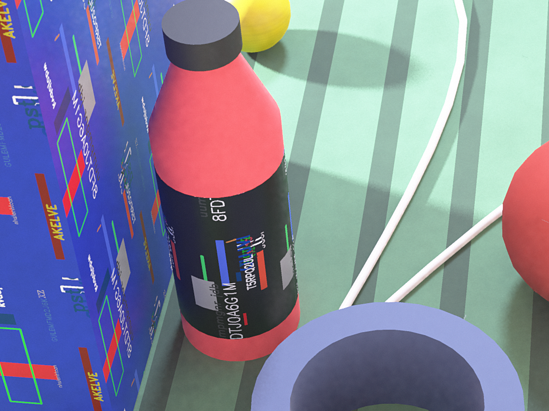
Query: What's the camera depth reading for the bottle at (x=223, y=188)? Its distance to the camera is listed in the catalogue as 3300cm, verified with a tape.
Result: It looks closer to 62cm, so I'd double-check that 3300cm.
